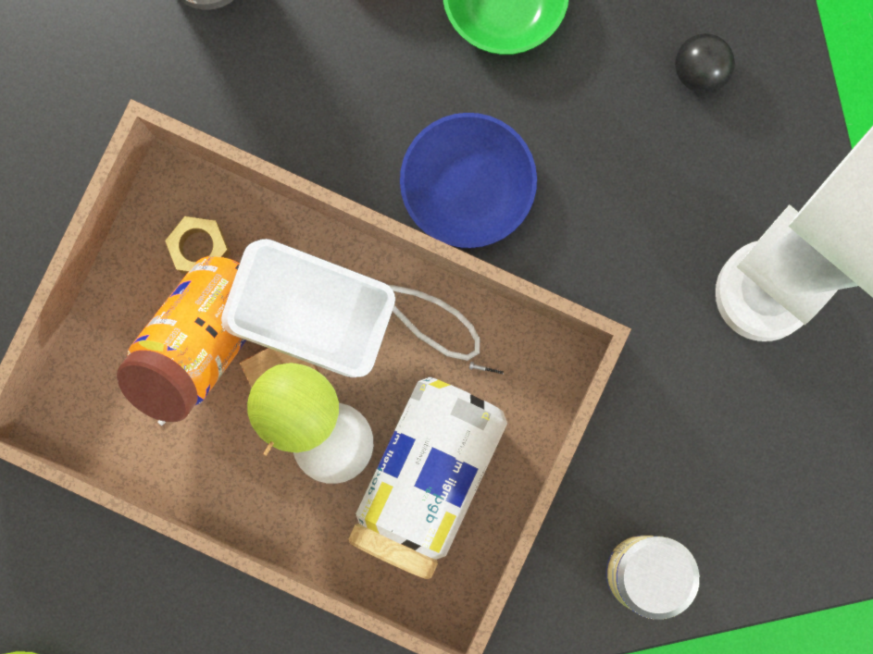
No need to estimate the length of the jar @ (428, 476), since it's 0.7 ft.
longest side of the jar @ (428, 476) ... 0.7 ft
